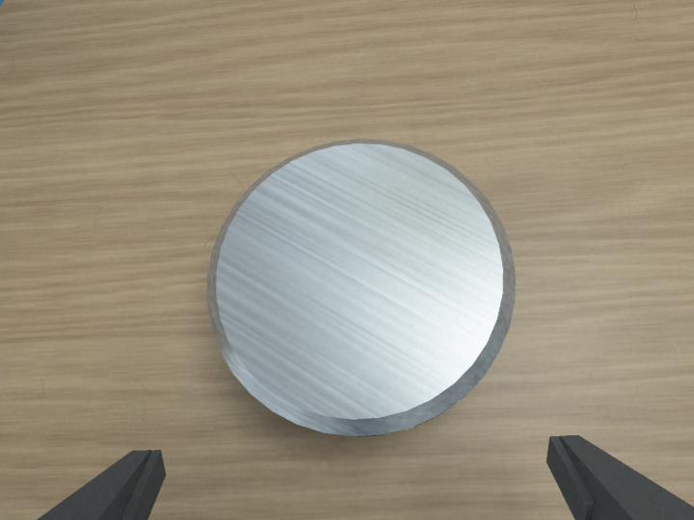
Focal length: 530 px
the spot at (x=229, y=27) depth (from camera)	0.217 m
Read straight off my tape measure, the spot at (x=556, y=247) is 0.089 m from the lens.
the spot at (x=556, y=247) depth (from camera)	0.089 m
